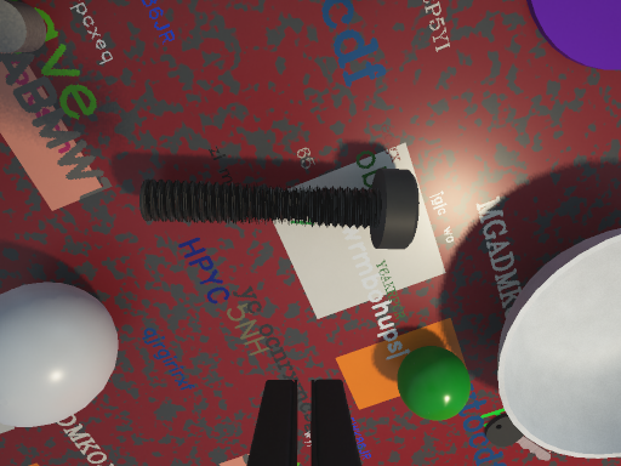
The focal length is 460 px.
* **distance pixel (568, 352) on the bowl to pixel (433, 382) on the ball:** 97 millimetres.
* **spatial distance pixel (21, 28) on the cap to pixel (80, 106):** 38 millimetres.
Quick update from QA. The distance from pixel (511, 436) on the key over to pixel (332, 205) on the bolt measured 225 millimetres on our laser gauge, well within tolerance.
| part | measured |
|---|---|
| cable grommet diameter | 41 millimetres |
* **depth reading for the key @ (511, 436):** 320 millimetres.
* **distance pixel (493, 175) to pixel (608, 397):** 167 millimetres.
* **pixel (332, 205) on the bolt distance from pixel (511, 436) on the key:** 225 millimetres.
